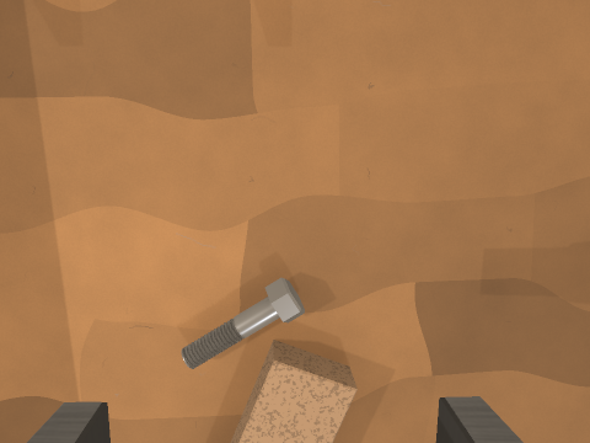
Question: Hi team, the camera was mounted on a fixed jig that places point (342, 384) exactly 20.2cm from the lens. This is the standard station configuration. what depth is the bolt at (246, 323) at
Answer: about 20.2cm

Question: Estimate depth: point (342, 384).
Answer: 20.2cm

